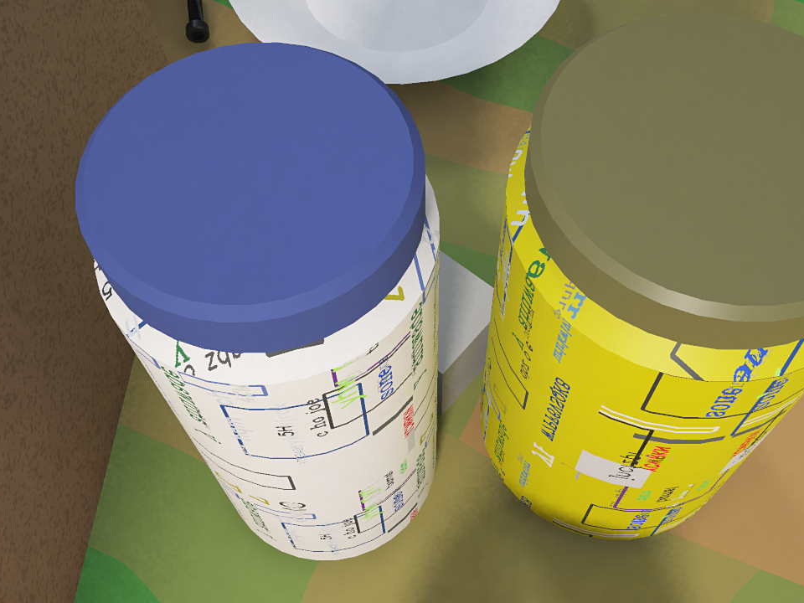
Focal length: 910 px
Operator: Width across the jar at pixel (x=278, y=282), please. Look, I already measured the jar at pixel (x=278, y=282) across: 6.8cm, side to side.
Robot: 6.8cm
